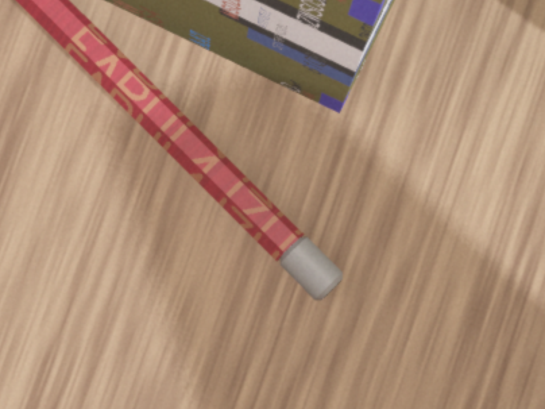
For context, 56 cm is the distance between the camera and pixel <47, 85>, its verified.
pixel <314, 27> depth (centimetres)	49.7
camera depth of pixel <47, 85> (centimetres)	56
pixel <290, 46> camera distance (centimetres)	52.2
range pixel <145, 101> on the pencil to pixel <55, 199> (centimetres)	3
